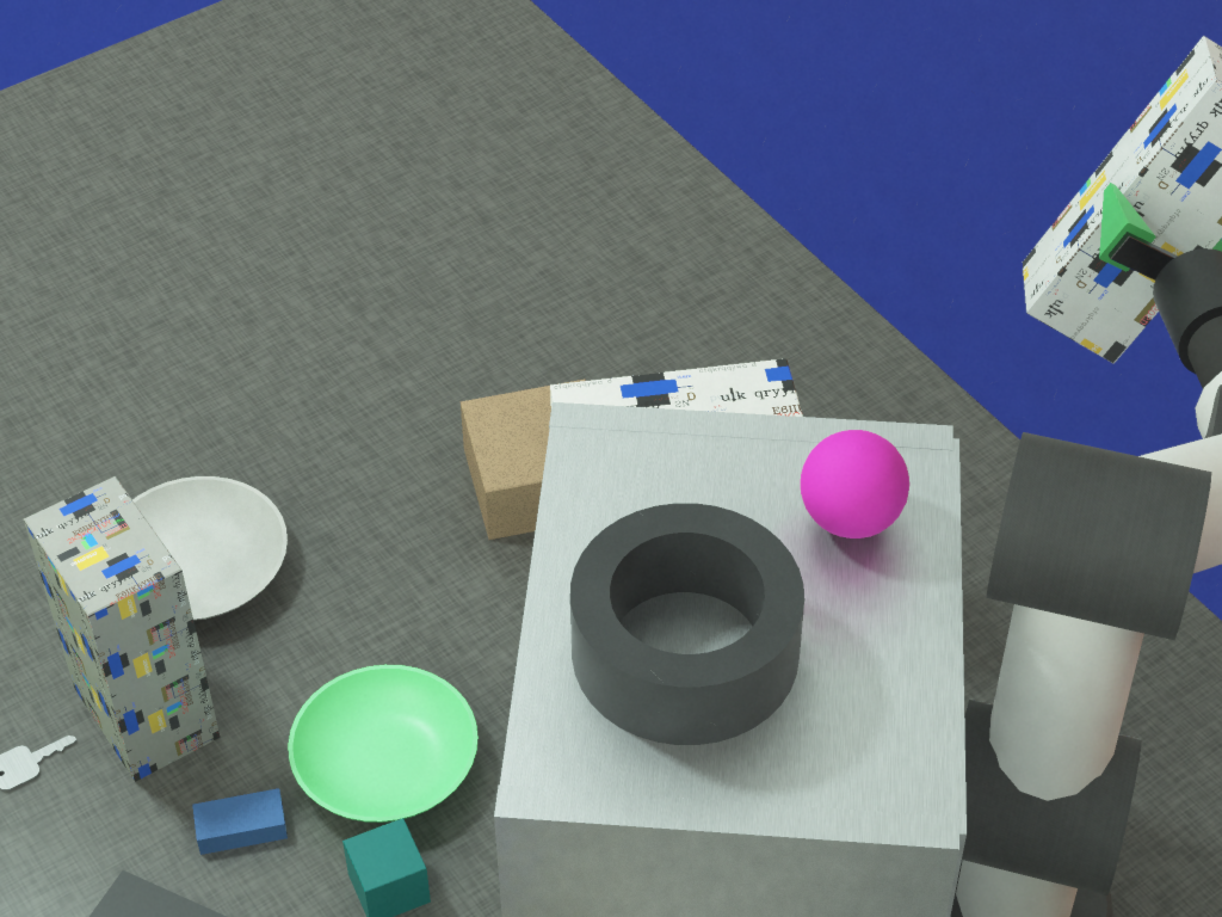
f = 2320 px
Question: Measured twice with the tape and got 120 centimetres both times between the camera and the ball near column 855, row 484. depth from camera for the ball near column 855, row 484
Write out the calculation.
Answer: Depth = 120.0 cm (from the question)
No estimate is needed, so the answer is 120.0 cm.
